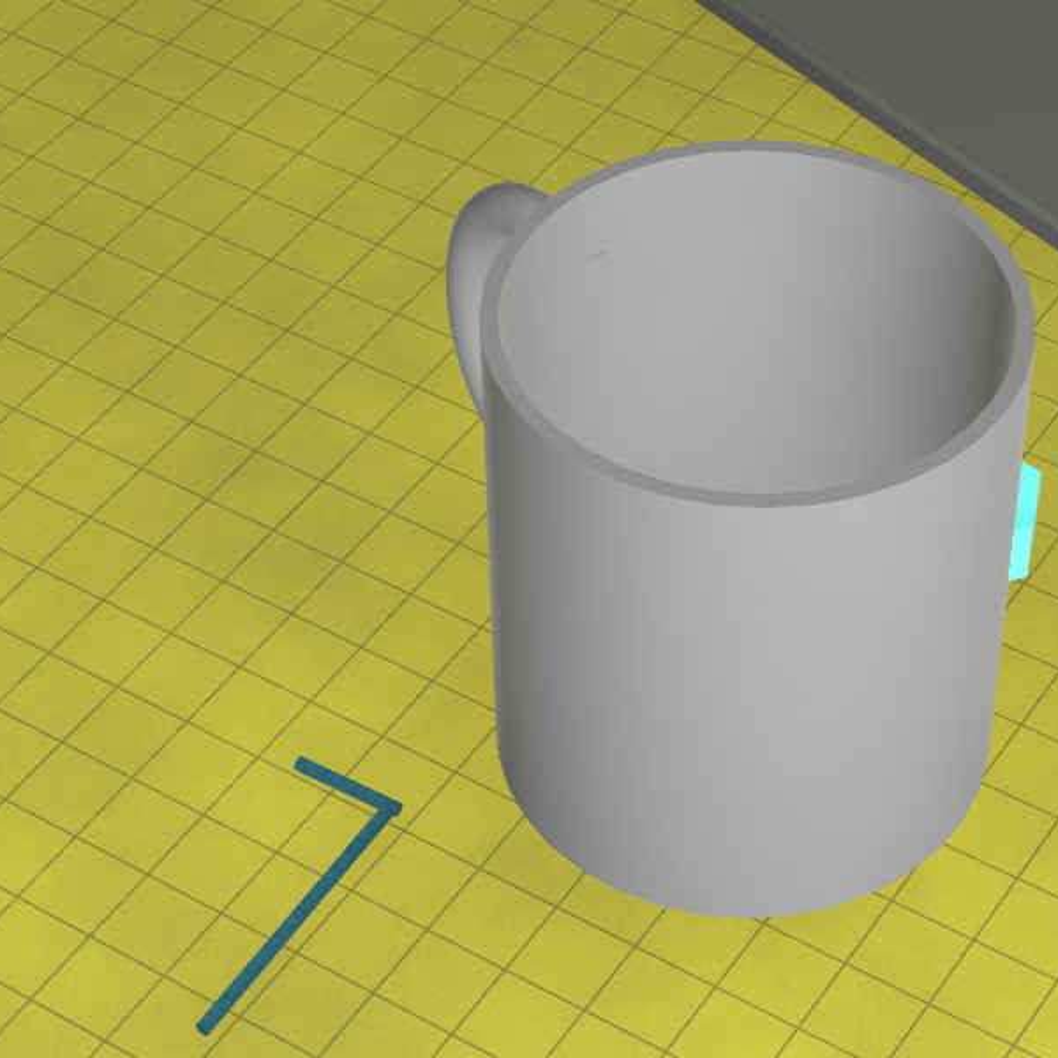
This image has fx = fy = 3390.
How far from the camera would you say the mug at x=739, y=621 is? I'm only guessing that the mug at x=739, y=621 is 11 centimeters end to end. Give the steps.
Actual span ~ 13.2 cm
Edge pixels: (722, 141), (808, 910)
Apparent span = sqrt((808 - 722)**2 + (910 - 141)**2) = 774 px
Depth = focal length * actual span / apparent span = 3390 * 13.2 / 774 = 57.8 cm
